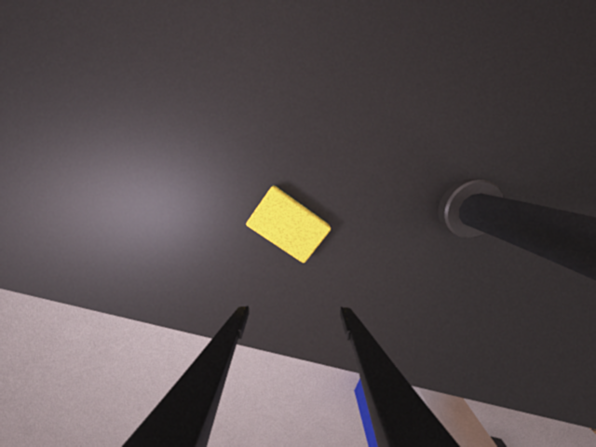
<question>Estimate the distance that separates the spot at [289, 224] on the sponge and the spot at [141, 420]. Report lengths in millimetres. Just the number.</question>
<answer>2273</answer>
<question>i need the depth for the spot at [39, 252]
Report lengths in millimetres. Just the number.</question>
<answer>387</answer>
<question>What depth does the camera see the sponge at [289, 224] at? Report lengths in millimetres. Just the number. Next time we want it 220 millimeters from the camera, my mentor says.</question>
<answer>354</answer>
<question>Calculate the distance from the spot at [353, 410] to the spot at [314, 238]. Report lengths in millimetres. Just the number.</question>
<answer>1947</answer>
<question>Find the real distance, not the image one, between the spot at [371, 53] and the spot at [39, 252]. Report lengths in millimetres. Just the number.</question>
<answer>587</answer>
